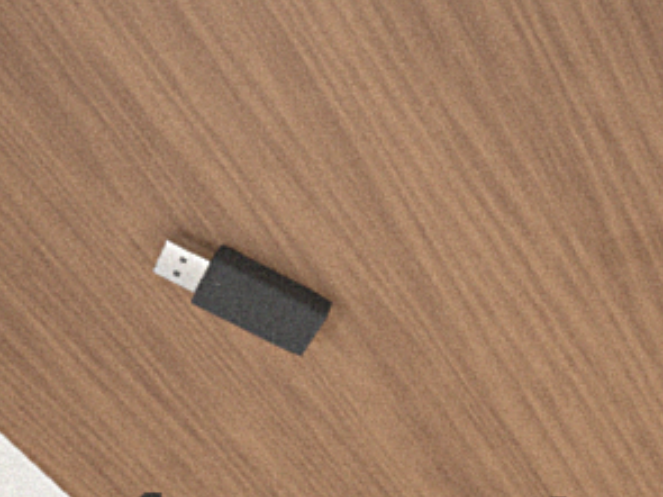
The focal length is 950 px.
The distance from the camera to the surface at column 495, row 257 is 23.2 cm.
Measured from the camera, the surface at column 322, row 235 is 24.1 cm away.
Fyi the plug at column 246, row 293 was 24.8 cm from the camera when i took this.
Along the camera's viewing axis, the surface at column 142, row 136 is 23.6 cm out.
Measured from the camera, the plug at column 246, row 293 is 24.8 cm away.
